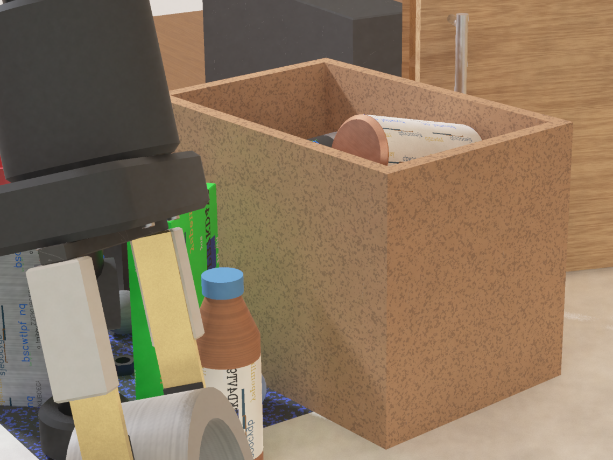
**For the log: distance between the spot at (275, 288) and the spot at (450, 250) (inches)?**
6.1 inches

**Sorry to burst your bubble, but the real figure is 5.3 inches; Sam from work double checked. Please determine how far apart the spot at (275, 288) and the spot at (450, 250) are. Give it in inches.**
5.3 inches

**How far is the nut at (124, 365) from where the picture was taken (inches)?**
43.4 inches

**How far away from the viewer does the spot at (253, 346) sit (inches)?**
36.7 inches

